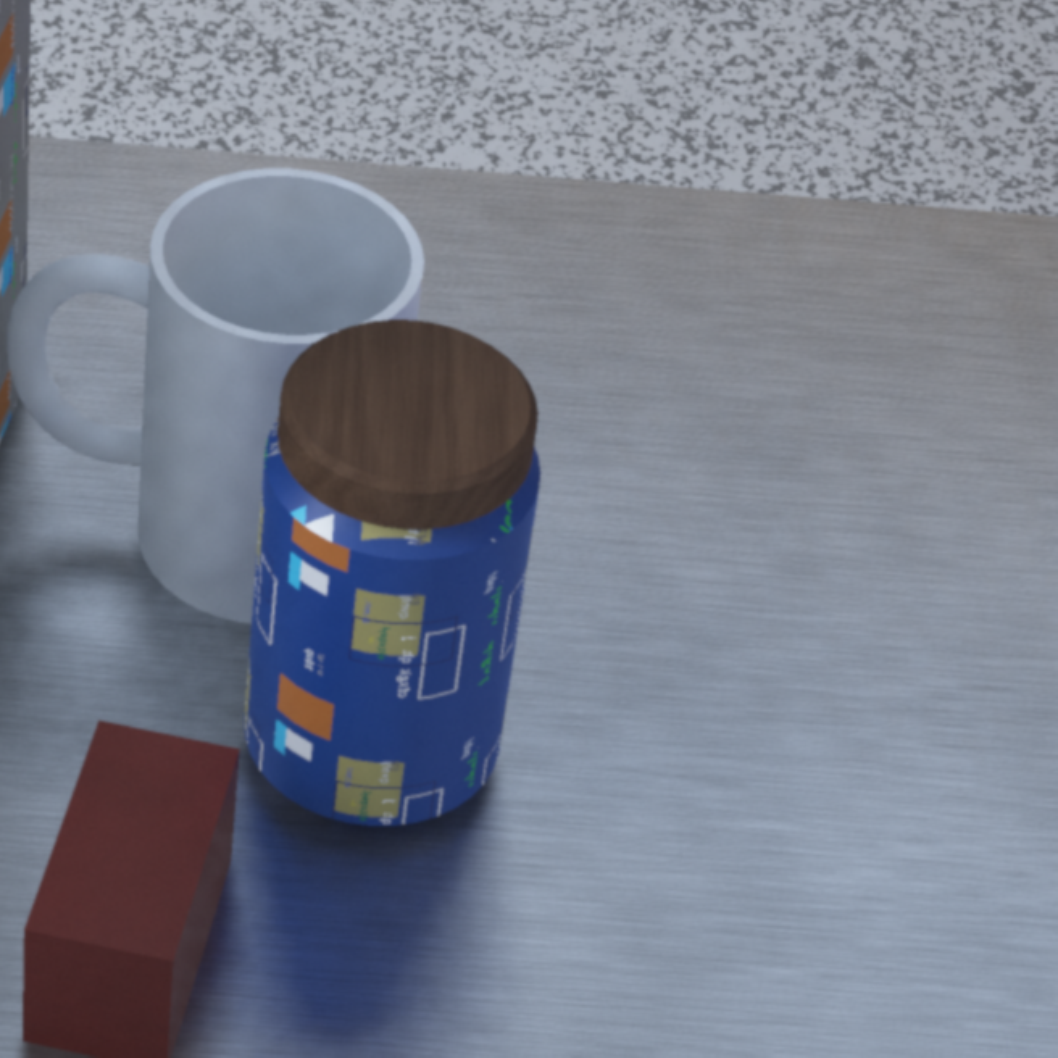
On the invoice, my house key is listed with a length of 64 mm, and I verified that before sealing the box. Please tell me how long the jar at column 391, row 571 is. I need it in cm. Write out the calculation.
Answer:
Depth ≈ 82.7 cm
Endpoints: (351, 821), (423, 321)
Size in the image = √((423 − 351)² + (821 − 321)²) = 505 px
Focal length ≈ 3520 px
True size = depth × size in the image / focal length = 82.7 × 505 / 3520 = 11.9 cm
